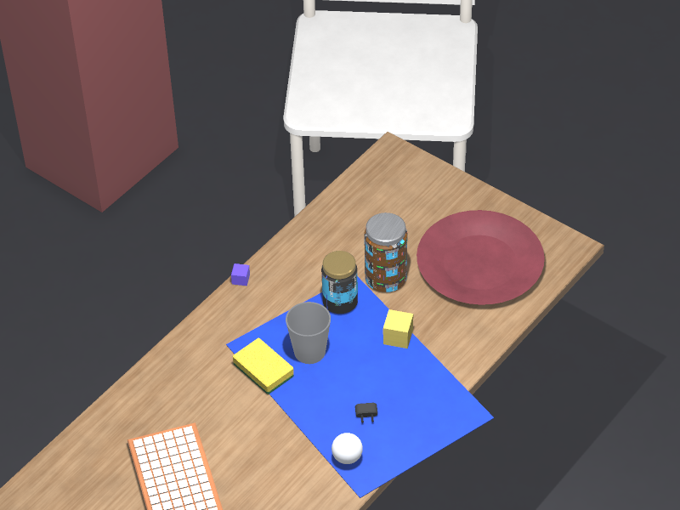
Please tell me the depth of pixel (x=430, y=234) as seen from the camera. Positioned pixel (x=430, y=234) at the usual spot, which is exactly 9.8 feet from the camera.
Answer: 9.8 feet
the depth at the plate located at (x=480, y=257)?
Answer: ~9.7 feet
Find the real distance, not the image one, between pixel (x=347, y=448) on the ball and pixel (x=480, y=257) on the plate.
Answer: ~1.5 feet
